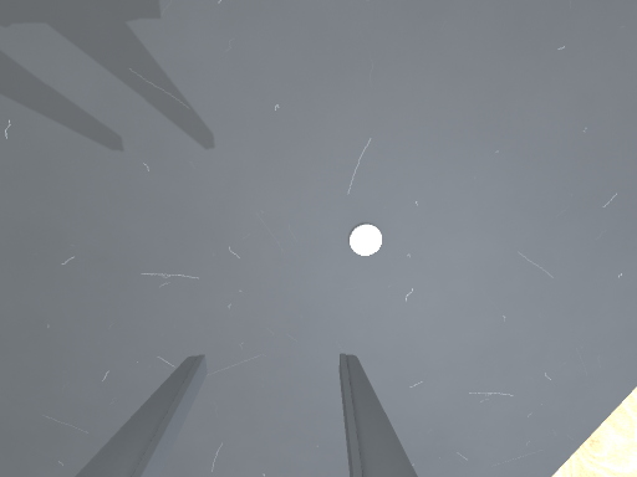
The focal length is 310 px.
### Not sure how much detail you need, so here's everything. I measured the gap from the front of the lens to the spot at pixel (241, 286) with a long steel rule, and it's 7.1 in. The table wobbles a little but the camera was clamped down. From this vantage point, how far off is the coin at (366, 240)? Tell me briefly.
6.8 in.

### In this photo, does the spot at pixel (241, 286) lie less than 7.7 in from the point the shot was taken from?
Yes

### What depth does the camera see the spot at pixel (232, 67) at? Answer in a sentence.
The depth is 5.7 in.

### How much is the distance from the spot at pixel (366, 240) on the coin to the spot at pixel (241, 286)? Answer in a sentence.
It comes to 3 in.

